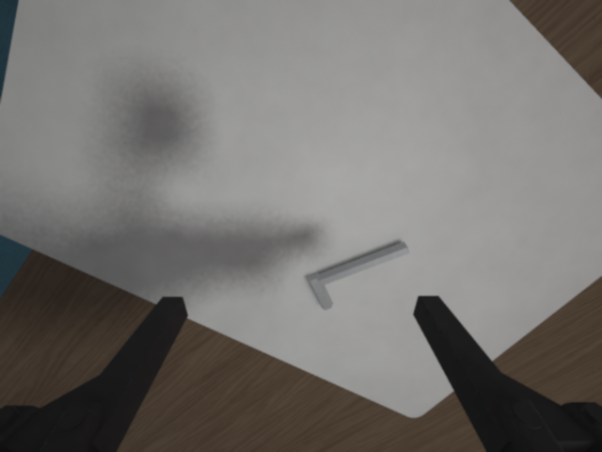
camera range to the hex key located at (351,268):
17.3 centimetres
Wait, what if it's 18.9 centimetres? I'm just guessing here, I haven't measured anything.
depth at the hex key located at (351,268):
17.3 centimetres
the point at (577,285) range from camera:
19.2 centimetres
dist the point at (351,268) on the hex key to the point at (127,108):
17 centimetres
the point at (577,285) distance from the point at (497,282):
6.5 centimetres
